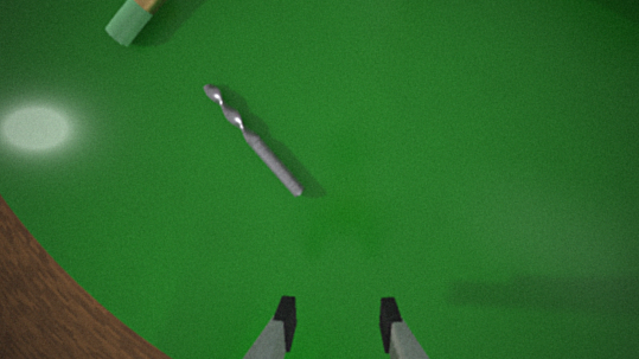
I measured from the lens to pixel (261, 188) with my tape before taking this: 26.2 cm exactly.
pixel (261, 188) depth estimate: 26.2 cm
